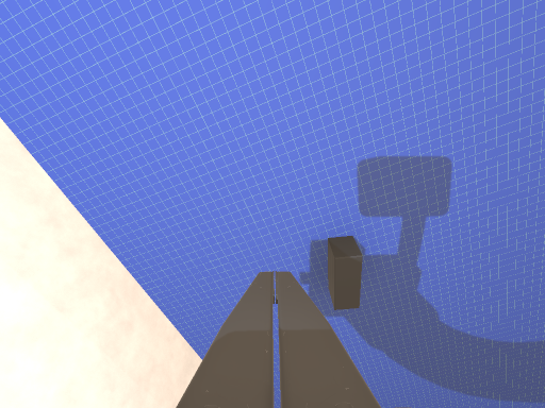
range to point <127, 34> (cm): 19.6
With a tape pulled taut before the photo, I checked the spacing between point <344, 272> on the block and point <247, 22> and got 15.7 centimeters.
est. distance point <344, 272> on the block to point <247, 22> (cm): 15.7
